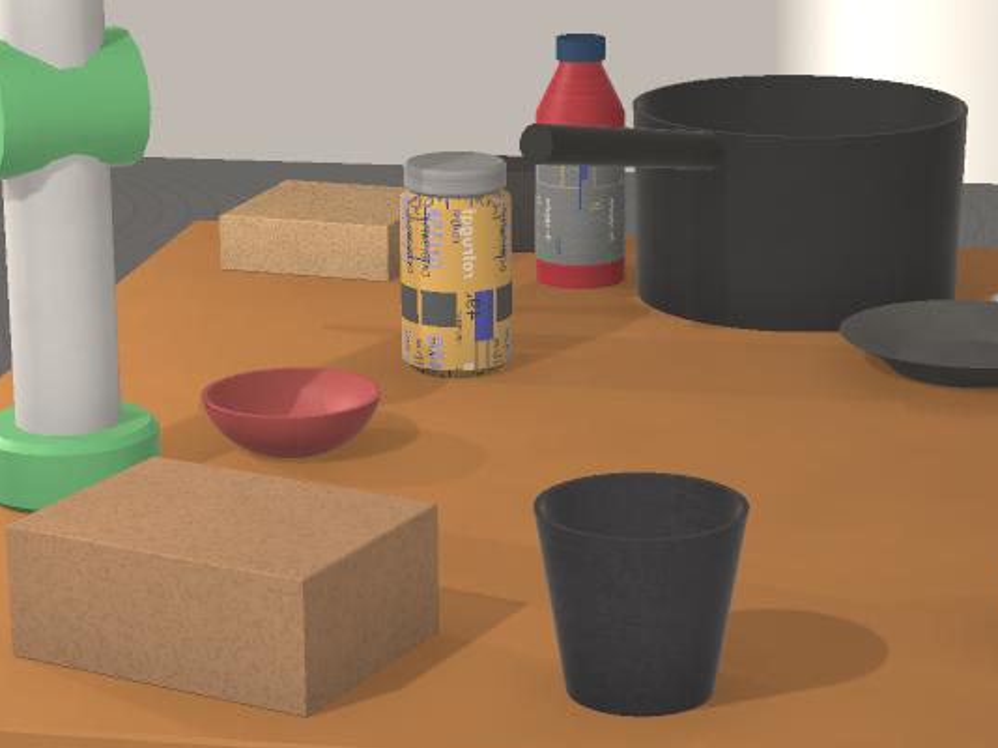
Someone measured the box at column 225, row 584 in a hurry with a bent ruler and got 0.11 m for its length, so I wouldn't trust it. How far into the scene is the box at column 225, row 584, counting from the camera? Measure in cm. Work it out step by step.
Physical size ≈ 17.9 cm
Opposite edges: (8, 549), (437, 621)
Size in the image = √((437 - 8)² + (621 - 549)²) = 435 px
Focal length ≈ 2920 px
Depth = focal length · physical size / size in the image = 2920 · 17.9 / 435 = 120.2 cm
